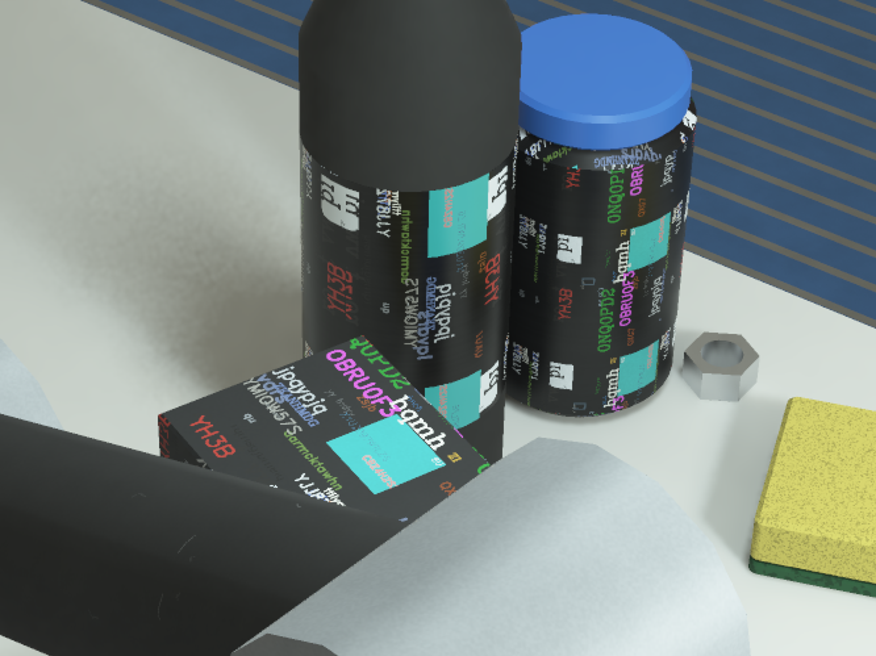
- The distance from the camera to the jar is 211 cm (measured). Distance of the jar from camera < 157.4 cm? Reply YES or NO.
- NO.
